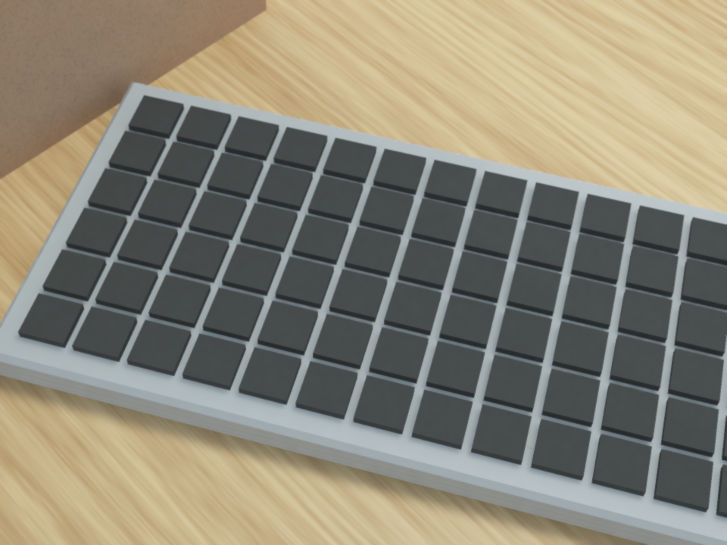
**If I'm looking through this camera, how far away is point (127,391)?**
Roughly 0.364 metres.

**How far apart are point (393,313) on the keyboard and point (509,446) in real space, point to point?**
Roughly 0.06 metres.

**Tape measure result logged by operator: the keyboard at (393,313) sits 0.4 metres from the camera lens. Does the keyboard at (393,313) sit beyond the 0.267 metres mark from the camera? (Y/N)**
Y.

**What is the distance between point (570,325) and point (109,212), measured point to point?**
Roughly 0.176 metres.

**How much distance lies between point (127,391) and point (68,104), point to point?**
Roughly 0.135 metres.

